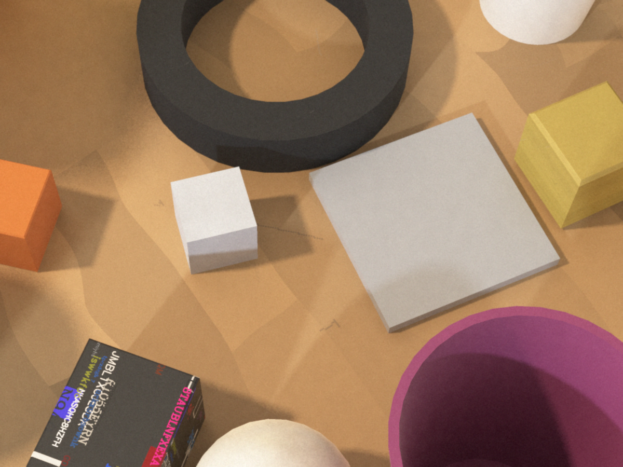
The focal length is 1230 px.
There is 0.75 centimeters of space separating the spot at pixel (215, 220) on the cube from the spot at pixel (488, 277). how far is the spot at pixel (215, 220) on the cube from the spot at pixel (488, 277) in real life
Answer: About 10.5 centimeters, going by the photo. Is 0.75 centimeters a typo?
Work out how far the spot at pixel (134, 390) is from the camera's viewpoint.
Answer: 40.4 centimeters
